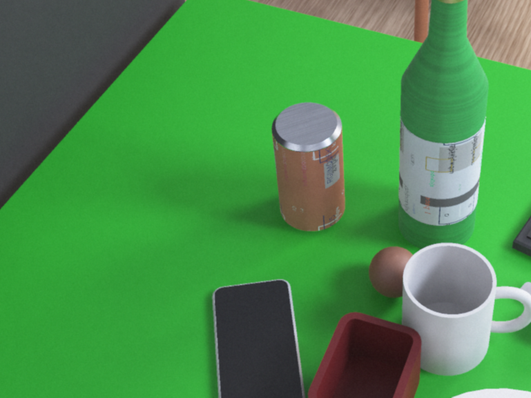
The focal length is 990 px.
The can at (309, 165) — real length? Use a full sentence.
The span of the can at (309, 165) along its longest direction is 13.2 cm.
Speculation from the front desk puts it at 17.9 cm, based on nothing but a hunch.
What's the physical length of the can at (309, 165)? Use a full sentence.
The longest visible dimension of the can at (309, 165) is 13.2 cm.
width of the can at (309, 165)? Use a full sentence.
The width across the can at (309, 165) works out to 6.3 cm.
